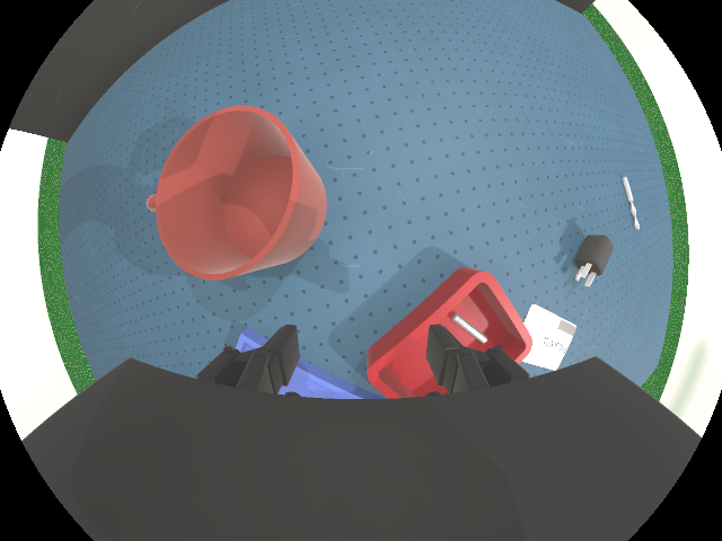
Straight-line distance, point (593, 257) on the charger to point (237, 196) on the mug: 12 inches.
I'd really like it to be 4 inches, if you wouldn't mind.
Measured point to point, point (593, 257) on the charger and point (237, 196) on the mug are 12 inches apart.
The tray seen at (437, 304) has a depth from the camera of 6 inches.
